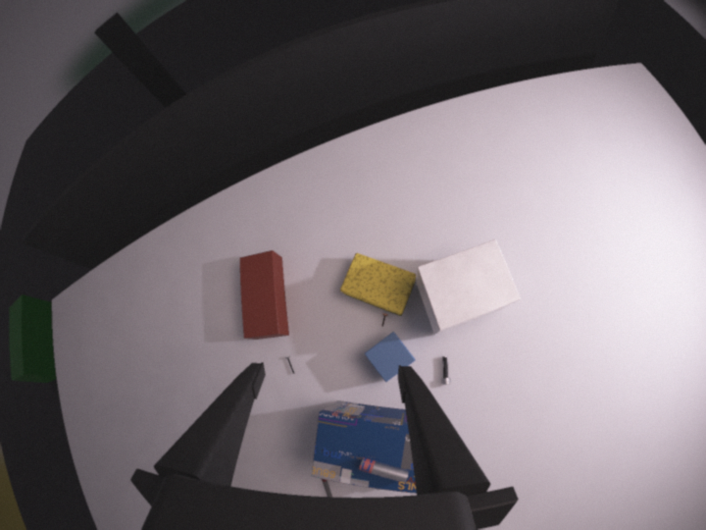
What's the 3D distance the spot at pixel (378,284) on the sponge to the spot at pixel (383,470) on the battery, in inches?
about 8.9 in
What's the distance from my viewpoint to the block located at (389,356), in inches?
about 14.3 in
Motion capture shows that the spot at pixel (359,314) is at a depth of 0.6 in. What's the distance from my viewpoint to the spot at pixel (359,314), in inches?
0.6 in can't be right. It looks like about 16.8 in.
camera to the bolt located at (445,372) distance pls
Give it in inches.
about 14.8 in
